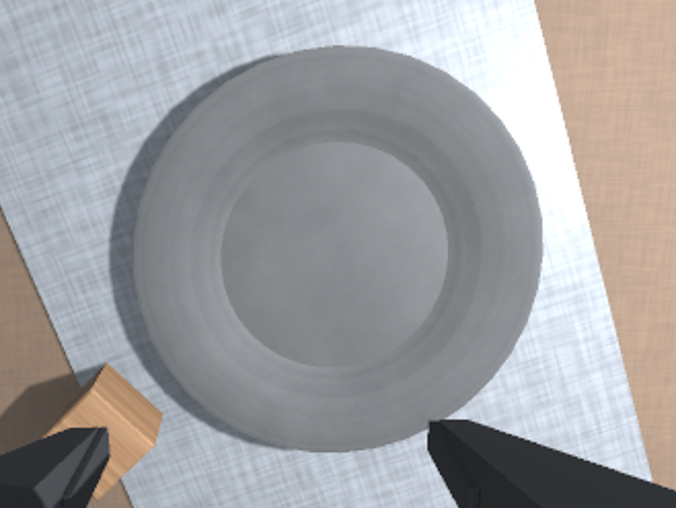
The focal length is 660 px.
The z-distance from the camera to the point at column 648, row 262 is 45 cm.
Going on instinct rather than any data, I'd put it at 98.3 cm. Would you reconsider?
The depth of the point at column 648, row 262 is 45 cm.
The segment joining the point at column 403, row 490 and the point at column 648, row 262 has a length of 21.3 cm.
